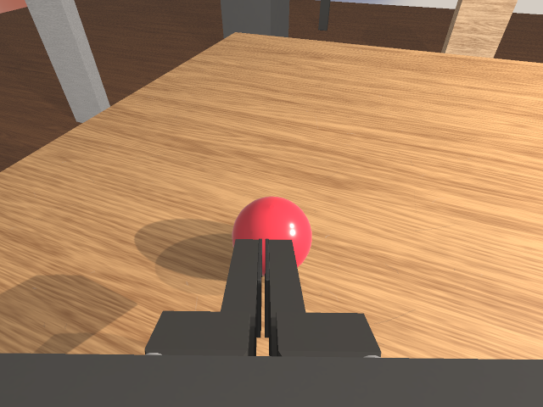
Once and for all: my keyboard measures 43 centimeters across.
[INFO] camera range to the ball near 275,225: 15 centimeters
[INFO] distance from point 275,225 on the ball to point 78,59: 177 centimeters
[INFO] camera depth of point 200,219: 20 centimeters
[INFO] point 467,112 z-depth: 31 centimeters
